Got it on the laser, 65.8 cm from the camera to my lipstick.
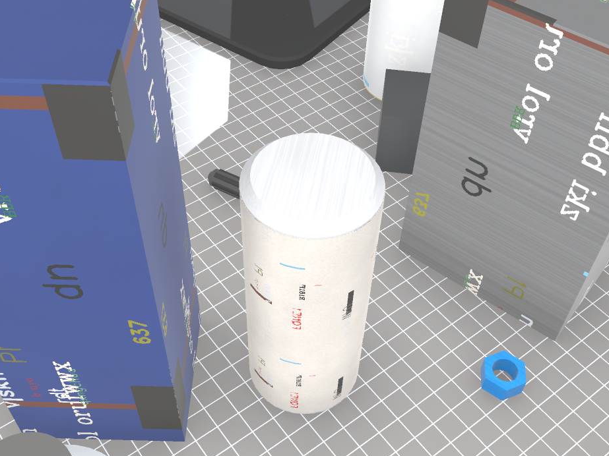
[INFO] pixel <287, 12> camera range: 55.9 cm
